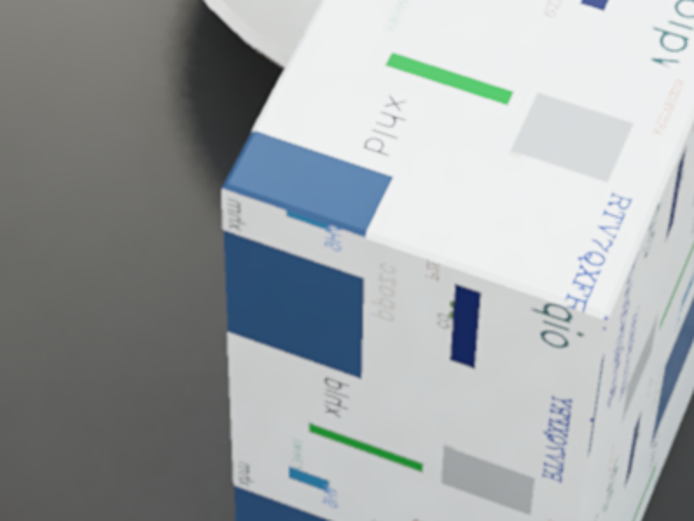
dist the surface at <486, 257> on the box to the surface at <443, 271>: 0.7 cm
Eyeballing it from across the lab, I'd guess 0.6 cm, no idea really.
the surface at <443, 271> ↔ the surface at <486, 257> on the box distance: 0.7 cm
